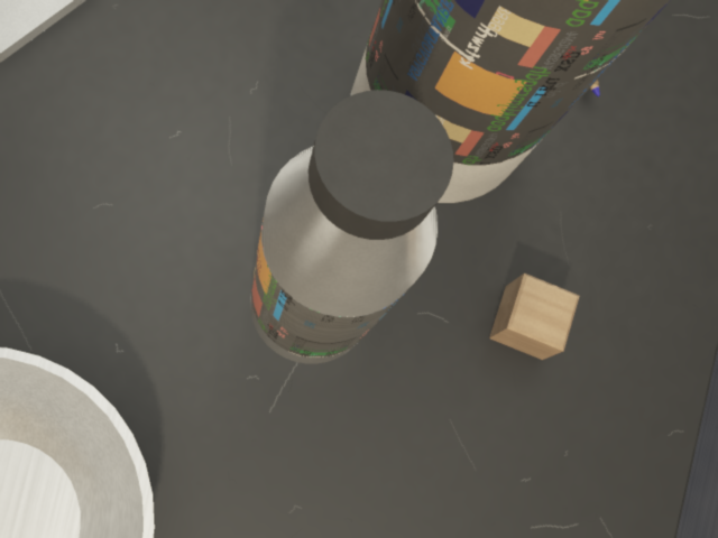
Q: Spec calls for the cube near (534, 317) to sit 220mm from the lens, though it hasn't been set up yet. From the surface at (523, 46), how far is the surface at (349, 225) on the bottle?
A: Around 78mm.
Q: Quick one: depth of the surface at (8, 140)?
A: Around 305mm.
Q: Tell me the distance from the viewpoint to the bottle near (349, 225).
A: Around 174mm.
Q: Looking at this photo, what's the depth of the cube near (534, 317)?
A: Around 297mm.
